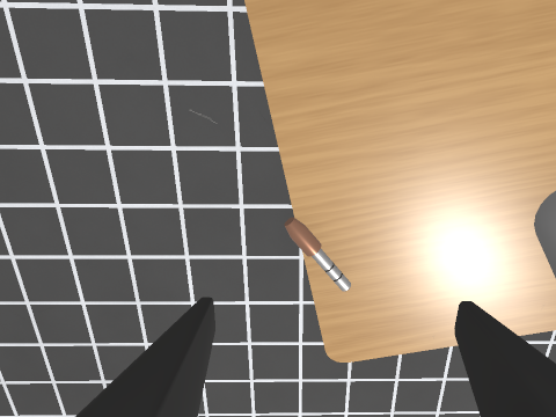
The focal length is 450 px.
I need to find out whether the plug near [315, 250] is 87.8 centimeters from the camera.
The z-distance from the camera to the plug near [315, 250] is 22.4 centimeters.
